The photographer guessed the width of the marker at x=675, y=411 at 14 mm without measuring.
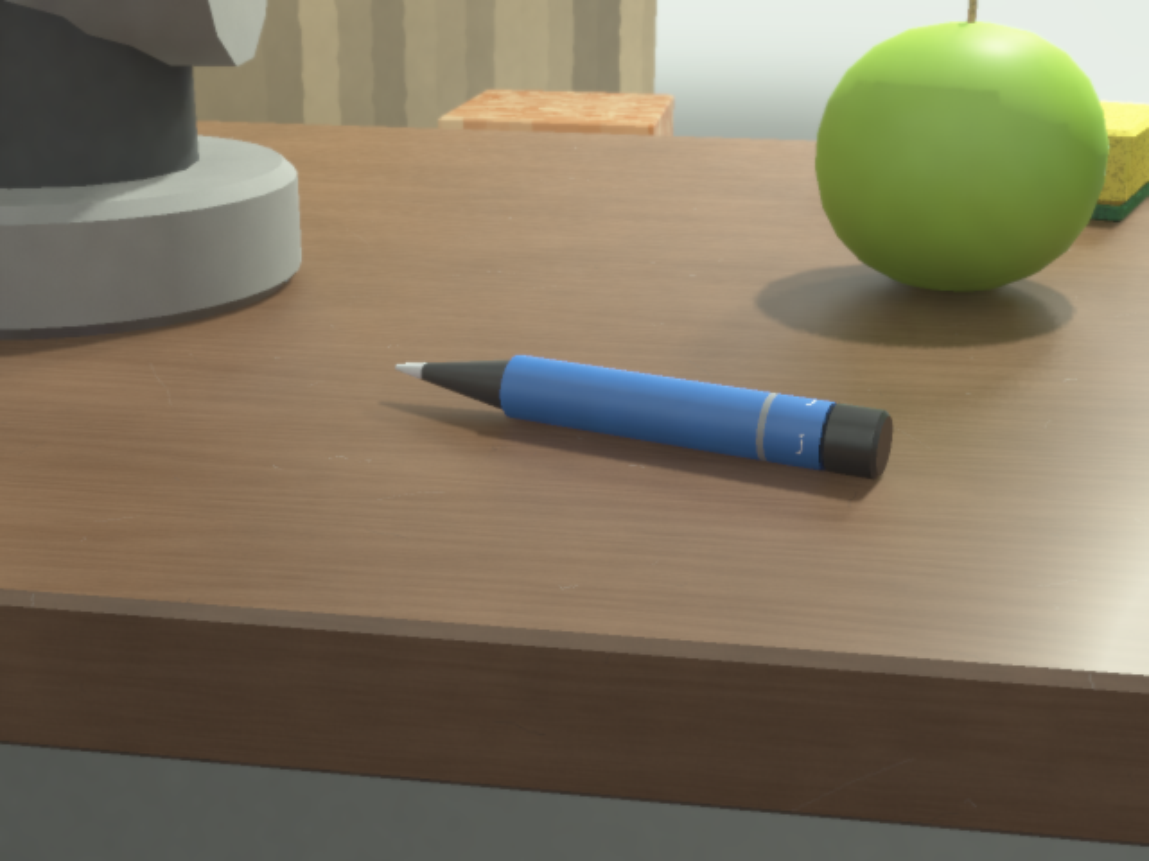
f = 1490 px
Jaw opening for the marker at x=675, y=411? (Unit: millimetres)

Something like 13 millimeters.

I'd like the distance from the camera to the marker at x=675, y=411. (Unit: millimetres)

Around 310 millimeters.

